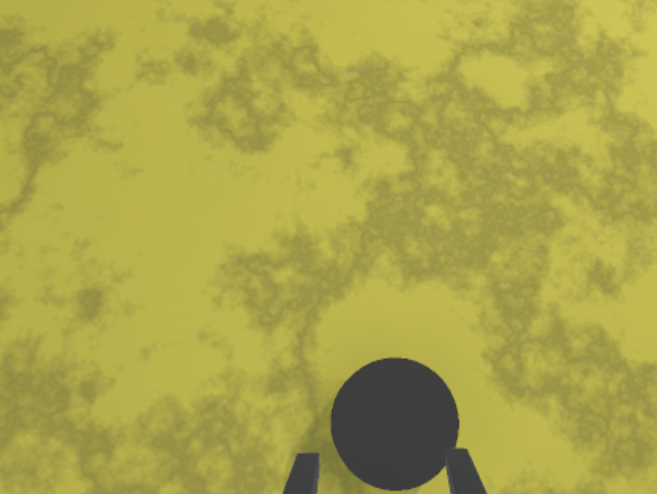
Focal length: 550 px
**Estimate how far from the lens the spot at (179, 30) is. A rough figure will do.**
26 cm.

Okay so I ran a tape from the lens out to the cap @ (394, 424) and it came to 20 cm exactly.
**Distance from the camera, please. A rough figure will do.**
20 cm.

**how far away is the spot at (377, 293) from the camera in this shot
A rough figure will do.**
23 cm.

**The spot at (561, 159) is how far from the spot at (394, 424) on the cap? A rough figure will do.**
14 cm.

